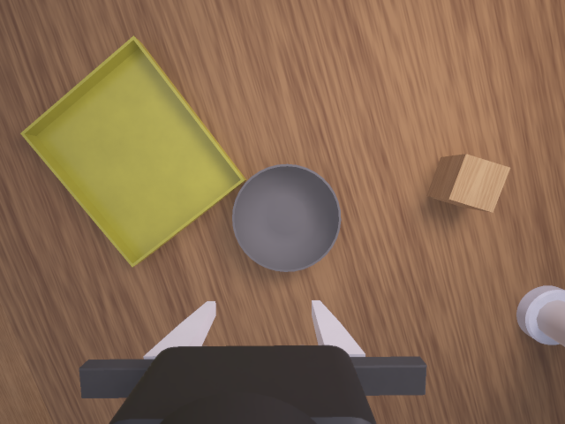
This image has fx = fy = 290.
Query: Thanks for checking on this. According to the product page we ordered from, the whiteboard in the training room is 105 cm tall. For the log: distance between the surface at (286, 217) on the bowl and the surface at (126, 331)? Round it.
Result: The distance is about 33 cm.
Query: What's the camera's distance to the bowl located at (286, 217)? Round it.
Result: It's about 44 cm away.
